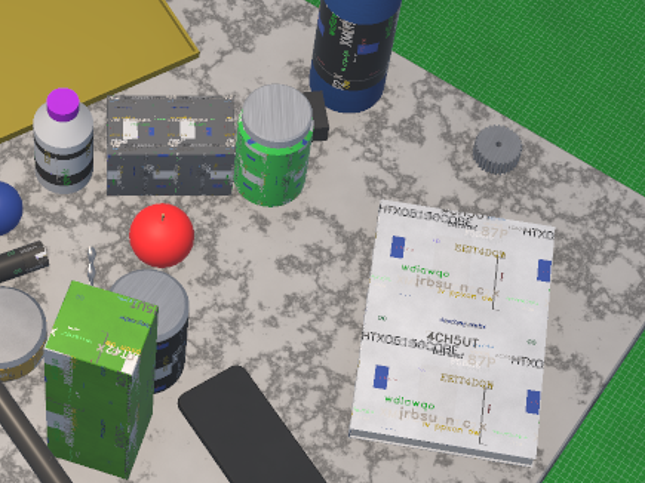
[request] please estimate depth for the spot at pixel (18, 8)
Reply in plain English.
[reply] Maybe 219 centimetres.
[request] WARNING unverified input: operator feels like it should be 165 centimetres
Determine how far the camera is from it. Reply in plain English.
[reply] Somewhere near 219 centimetres.
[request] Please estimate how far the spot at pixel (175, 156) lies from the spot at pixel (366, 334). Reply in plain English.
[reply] Roughly 24 centimetres.
